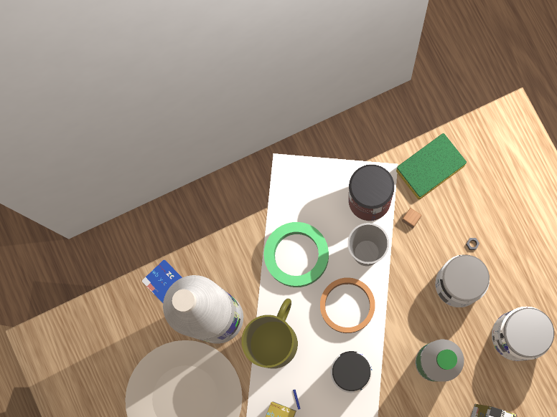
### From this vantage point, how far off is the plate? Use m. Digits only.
1.4

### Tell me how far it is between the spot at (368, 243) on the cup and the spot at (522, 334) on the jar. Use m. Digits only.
0.31

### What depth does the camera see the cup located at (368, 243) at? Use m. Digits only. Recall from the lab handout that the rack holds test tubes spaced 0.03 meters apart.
1.44

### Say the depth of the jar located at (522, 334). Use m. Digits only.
1.31

